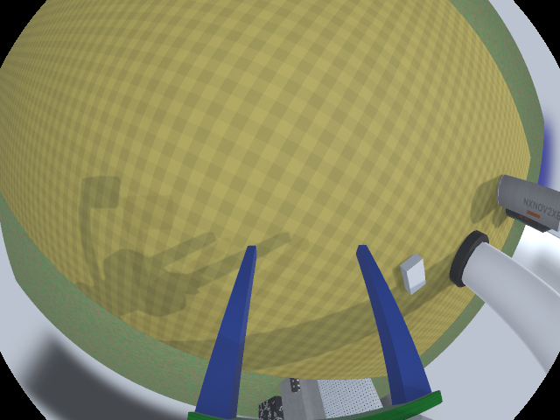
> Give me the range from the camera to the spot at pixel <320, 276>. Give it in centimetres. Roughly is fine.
Looks like 17 cm.
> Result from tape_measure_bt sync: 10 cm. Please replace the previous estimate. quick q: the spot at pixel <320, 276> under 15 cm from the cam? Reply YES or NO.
YES
